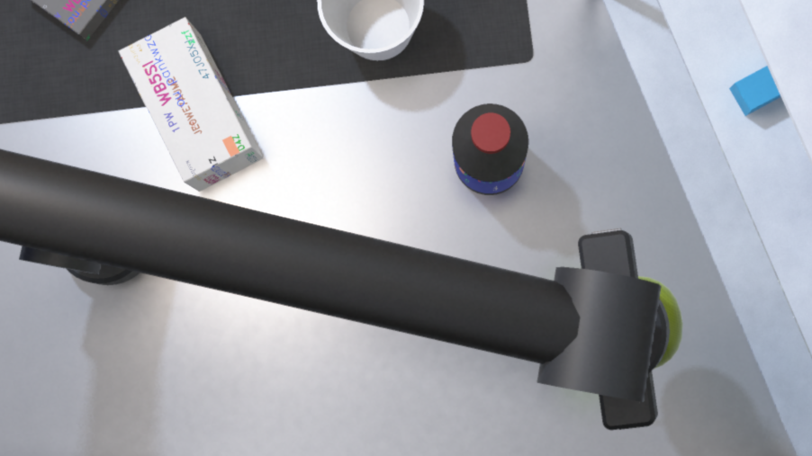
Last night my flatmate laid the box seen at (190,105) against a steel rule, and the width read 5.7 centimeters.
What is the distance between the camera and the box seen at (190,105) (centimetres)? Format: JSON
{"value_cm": 101.7}
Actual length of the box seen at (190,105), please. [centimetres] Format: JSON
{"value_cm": 11.5}
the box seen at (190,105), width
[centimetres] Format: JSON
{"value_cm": 5.7}
